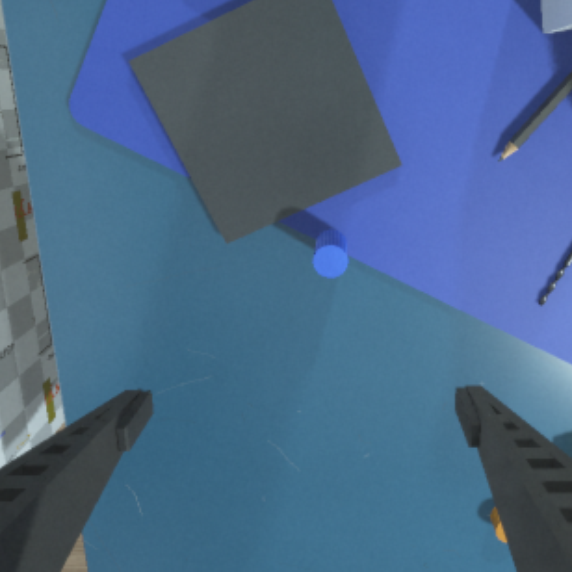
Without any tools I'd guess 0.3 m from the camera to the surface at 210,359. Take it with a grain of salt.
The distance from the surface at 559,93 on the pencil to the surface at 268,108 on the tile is 0.153 m.
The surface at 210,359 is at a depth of 0.321 m.
